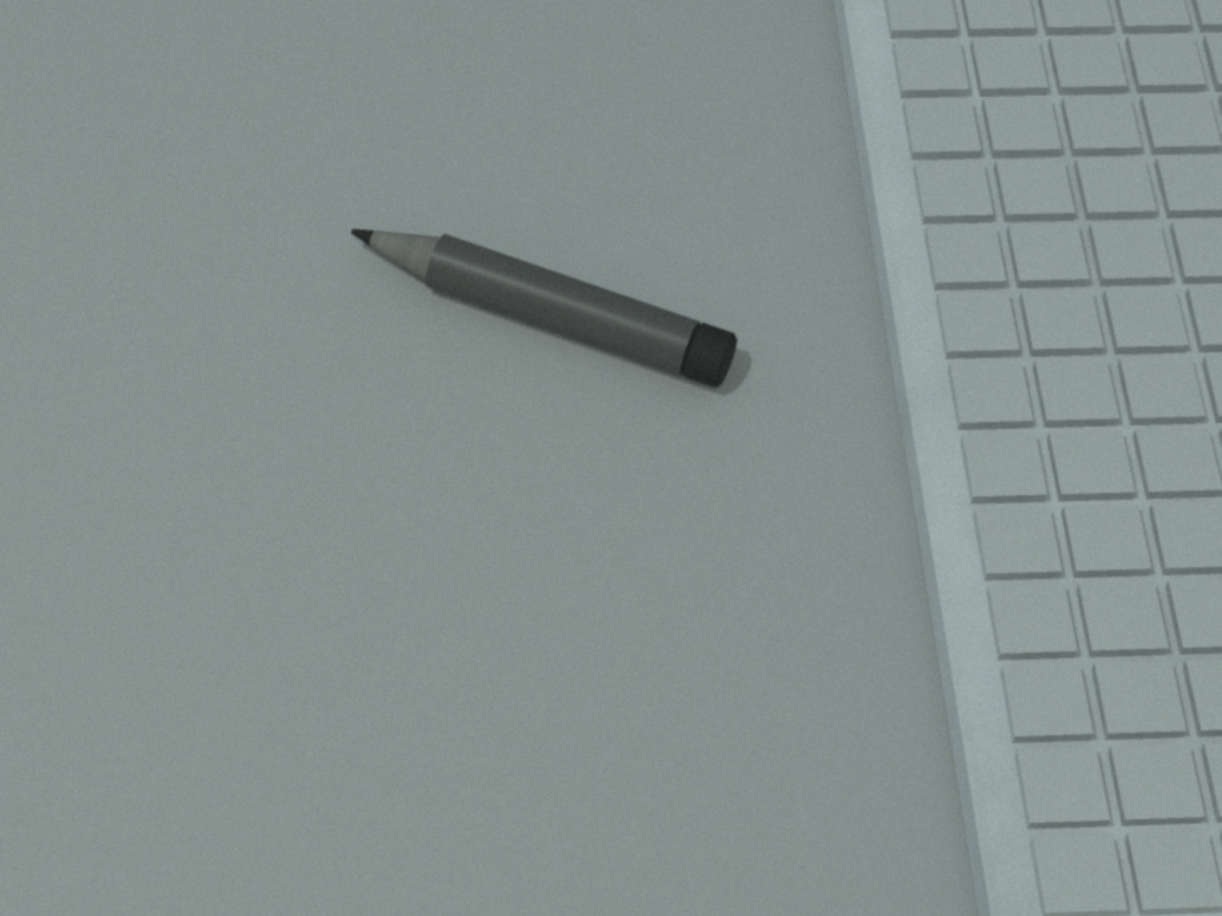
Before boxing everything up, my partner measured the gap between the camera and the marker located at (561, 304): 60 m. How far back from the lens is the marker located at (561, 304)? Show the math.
60 m can't be right, so I'll go by the picture.
Actual size ≈ 9.4 cm
Opposite edges: (351, 230), (731, 362)
Size in the image = √((731 − 351)² + (362 − 230)²) = 402 px
Focal length ≈ 2650 px
Depth = focal length × actual size ÷ size in the image = 2650 × 9.4 ÷ 402 = 62.0 cm
